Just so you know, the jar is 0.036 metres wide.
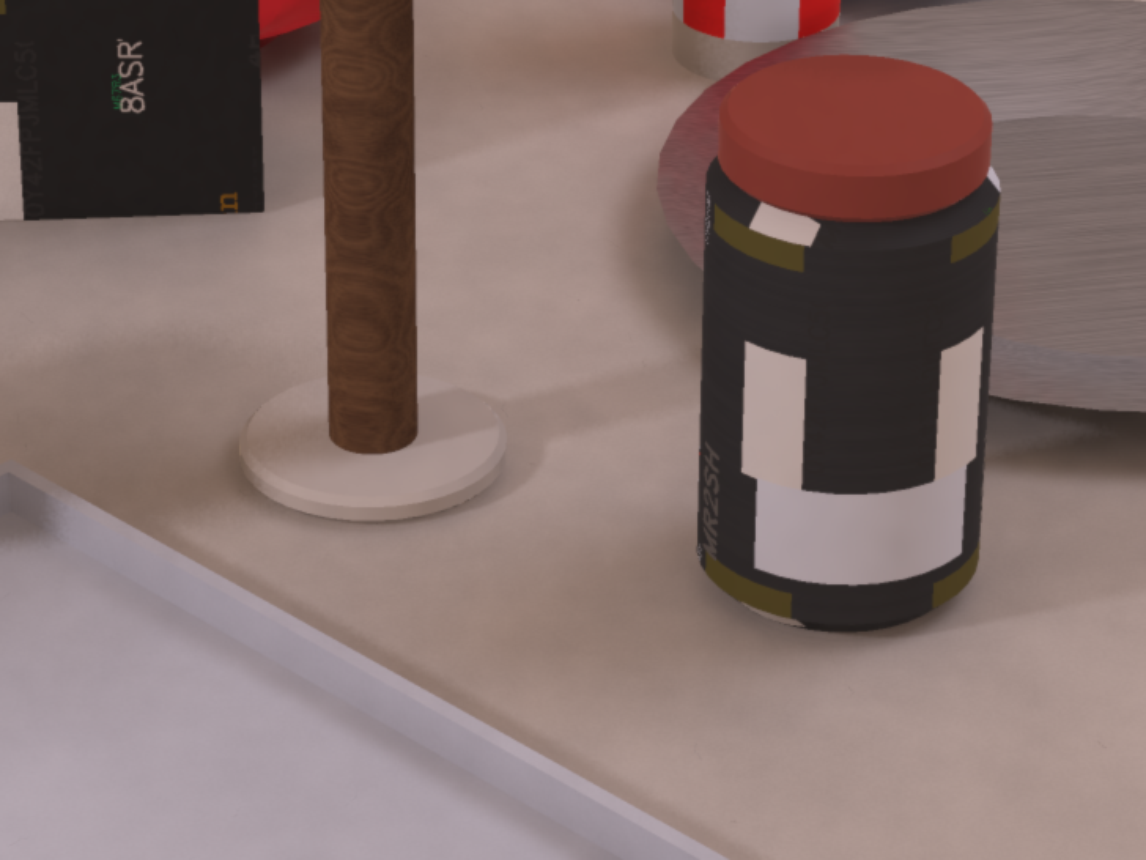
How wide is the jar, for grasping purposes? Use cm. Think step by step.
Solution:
Real size = 3.6 cm (your figure)
Answer: 3.6 cm
